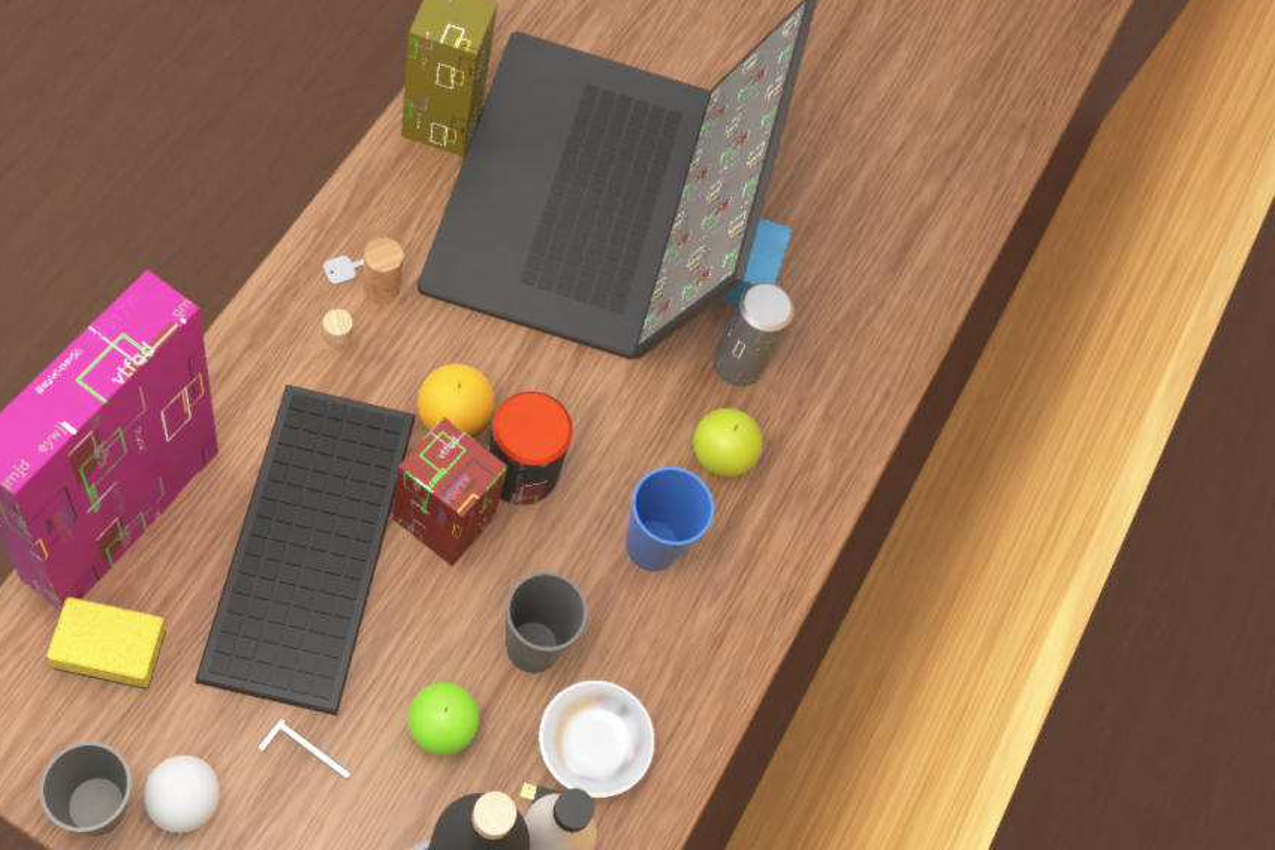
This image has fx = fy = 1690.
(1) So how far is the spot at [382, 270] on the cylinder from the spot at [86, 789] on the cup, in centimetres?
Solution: 55
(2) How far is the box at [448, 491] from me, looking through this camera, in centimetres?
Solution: 149
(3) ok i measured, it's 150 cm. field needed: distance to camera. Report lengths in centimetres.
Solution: 150
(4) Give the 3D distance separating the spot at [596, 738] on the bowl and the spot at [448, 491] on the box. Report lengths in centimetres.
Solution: 27
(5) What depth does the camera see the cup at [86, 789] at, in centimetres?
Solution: 147
